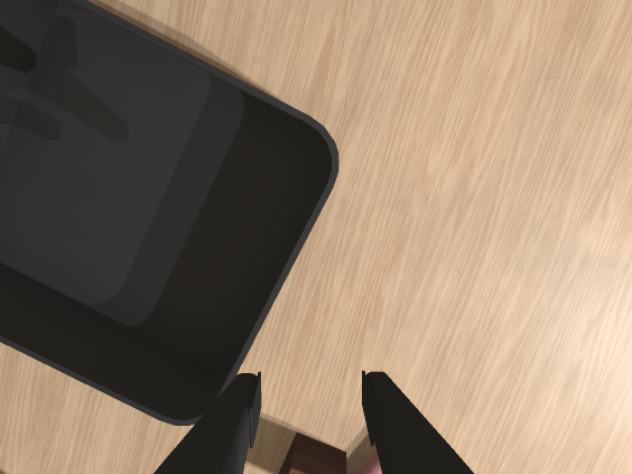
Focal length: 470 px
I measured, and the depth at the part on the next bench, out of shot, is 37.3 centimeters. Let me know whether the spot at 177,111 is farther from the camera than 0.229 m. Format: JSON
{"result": true}
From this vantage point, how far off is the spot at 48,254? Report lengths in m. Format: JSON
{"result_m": 0.318}
